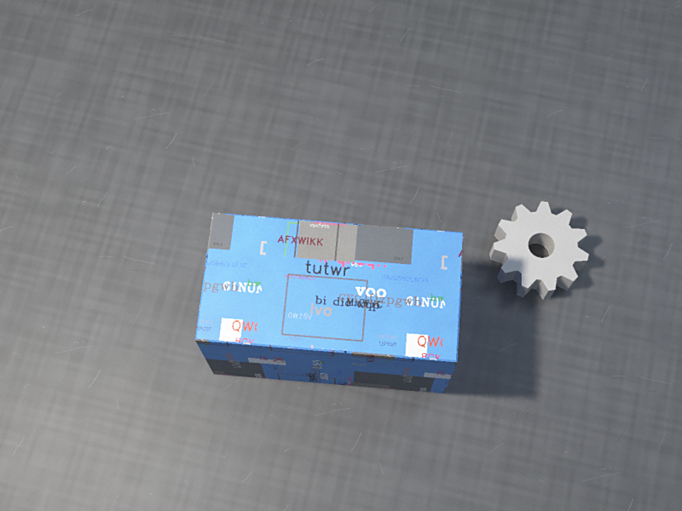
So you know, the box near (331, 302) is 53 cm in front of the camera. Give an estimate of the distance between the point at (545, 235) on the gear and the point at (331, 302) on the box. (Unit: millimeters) 149 mm
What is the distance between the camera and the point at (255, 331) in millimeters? 525 mm
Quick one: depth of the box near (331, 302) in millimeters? 530 mm
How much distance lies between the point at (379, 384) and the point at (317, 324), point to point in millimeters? 77 mm
